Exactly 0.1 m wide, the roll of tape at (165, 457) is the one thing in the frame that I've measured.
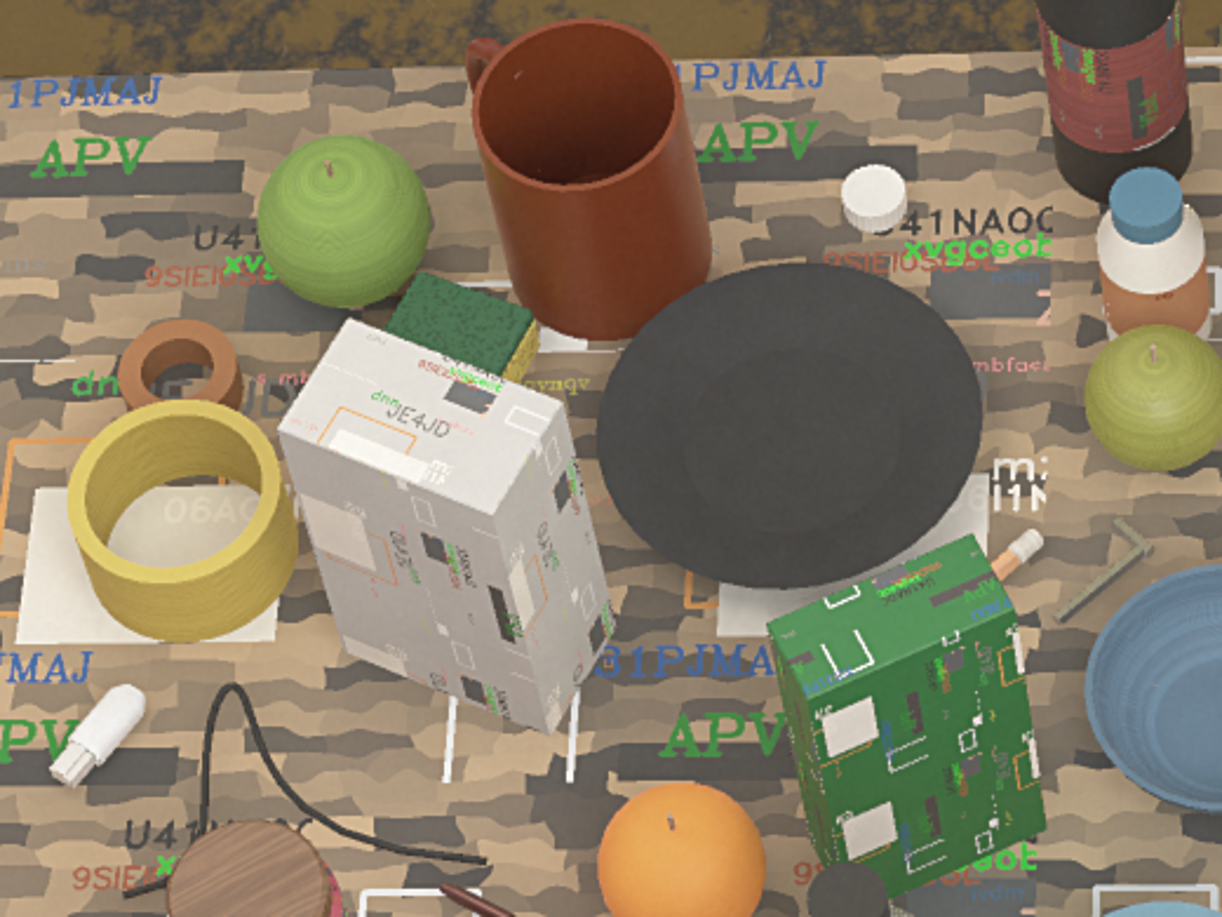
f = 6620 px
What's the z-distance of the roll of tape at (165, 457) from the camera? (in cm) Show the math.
Physical size = 10.0 cm, as given
Endpoints: (83, 554), (285, 486)
Size in the image = √((285 − 83)² + (554 − 486)²) = 213 px
Depth = focal length × physical size / size in the image = 6620 × 10.0 / 213 = 310.8 cm
